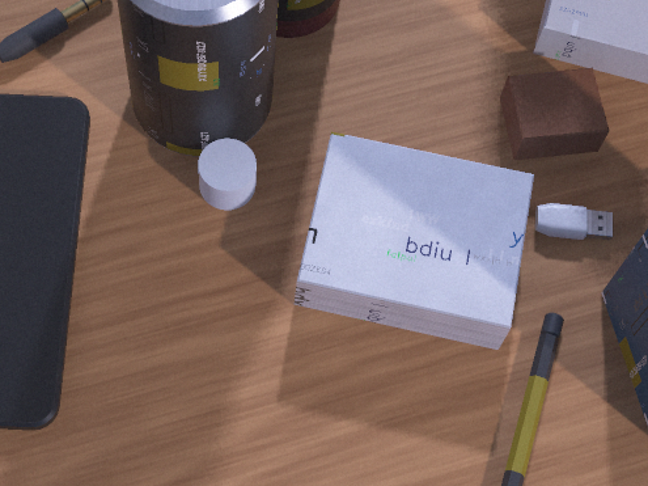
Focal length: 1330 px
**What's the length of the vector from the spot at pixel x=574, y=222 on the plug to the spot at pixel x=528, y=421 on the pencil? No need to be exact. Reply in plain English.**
Just about 9 cm.

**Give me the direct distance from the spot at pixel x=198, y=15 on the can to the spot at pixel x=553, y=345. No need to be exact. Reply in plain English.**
Just about 21 cm.

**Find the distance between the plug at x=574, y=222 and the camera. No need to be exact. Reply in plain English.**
It's 60 cm away.

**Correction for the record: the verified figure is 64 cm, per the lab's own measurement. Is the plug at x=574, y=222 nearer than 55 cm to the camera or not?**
No

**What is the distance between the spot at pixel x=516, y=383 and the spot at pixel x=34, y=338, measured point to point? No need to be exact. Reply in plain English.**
I get 22 cm.

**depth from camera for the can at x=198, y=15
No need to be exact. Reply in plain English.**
The camera is 53 cm from the can at x=198, y=15.

